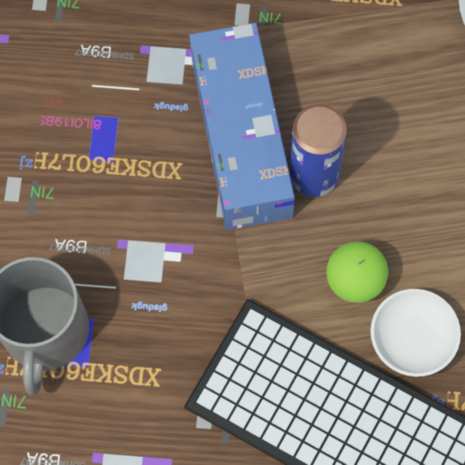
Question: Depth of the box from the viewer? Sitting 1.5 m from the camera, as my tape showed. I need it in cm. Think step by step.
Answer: Distance ~ 150.0 cm (given)
There's nothing to calculate: the depth is 150.0 cm.
